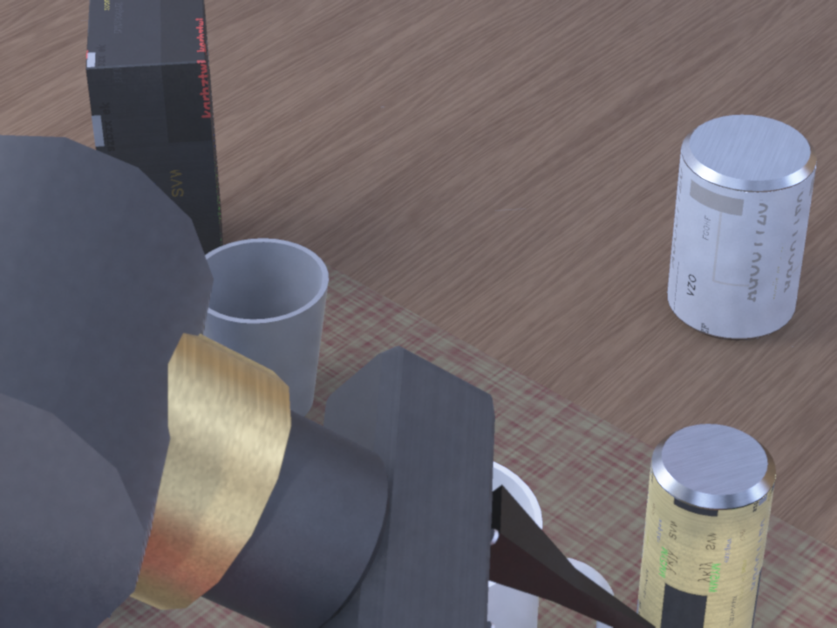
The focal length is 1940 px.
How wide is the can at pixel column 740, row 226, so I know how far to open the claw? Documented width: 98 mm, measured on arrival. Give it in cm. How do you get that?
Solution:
True size = 9.8 cm (from the question)
No estimate is needed, so the answer is 9.8 cm.
